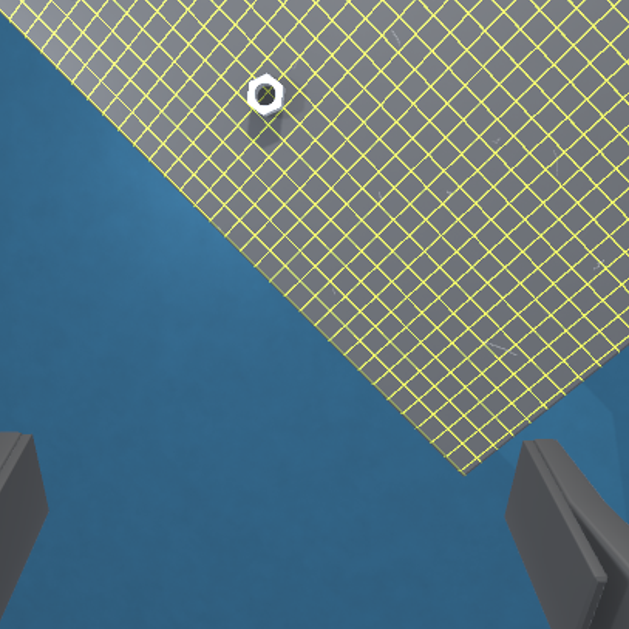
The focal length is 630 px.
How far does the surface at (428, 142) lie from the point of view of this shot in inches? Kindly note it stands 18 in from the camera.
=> 18 in.
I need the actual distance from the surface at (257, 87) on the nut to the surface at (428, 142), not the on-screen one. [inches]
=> It comes to 5.1 in.
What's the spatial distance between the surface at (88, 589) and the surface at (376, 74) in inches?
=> I get 77.7 in.
